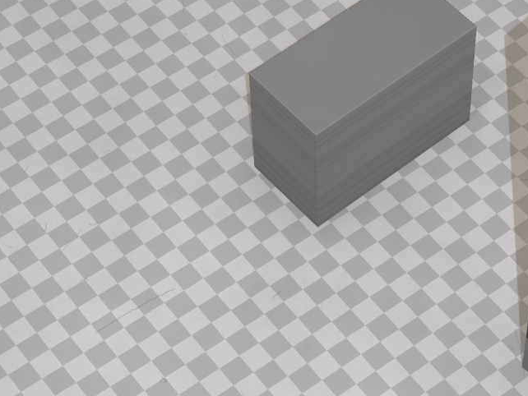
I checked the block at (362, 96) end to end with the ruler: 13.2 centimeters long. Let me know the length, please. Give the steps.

Real size = 13.2 cm (from the question)
Answer: 13.2 cm
